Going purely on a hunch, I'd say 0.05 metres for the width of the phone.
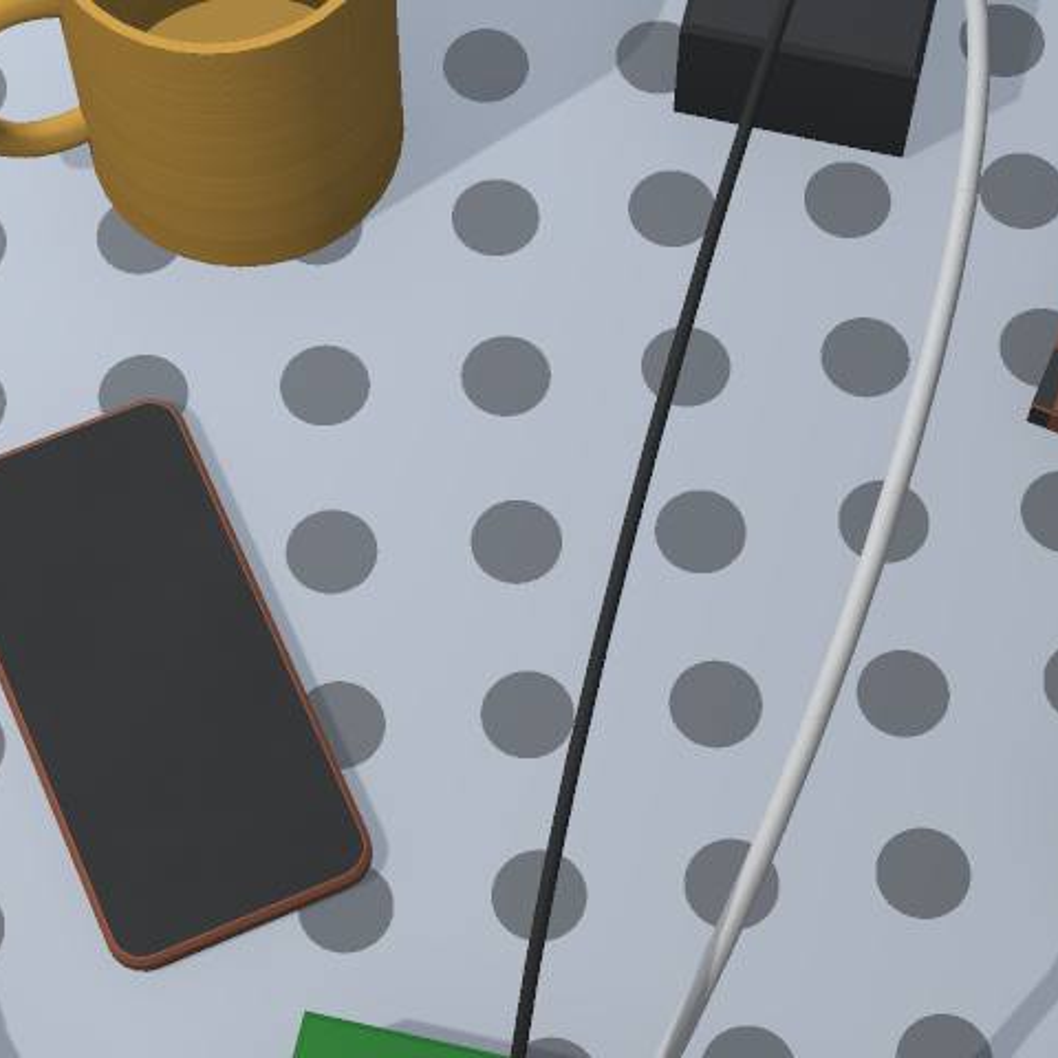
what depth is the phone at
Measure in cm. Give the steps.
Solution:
Real size ≈ 7.1 cm
Edges: (22, 734), (277, 629)
Size in pixels = sqrt((277 - 22)^2 + (734 - 629)^2) = 276 px
Focal length ≈ 3340 px
Distance = focal length * real size / size in pixels = 3340 * 7.1 / 276 = 85.9 cm
